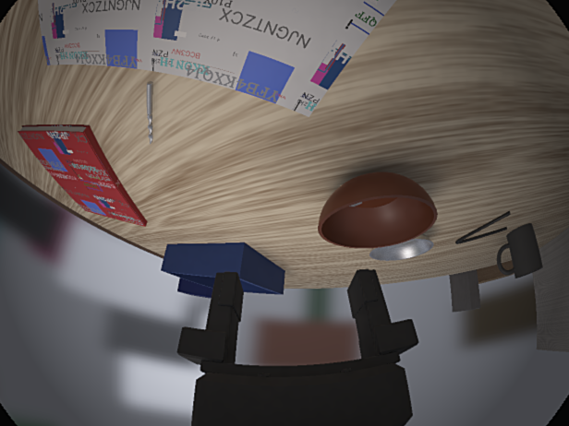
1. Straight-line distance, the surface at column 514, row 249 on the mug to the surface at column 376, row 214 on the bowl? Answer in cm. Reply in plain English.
Roughly 34.6 centimetres.
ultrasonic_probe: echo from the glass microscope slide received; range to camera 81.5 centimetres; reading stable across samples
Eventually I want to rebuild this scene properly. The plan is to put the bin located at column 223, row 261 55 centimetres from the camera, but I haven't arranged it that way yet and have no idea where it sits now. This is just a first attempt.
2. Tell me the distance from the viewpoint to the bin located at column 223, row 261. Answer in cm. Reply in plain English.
Depth: 33.2 centimetres.
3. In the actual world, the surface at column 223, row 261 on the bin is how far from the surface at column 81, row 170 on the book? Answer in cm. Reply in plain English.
About 25.3 centimetres apart.
